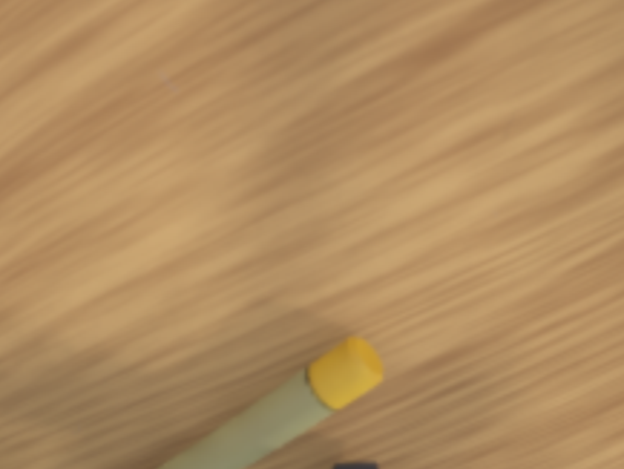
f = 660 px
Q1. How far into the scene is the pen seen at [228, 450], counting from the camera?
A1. The camera is 11 centimeters from the pen seen at [228, 450].

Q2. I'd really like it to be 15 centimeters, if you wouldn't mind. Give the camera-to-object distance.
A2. It's roughly 11 centimeters from the lens.

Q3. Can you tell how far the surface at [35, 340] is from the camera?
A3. About 11 centimeters from the camera.

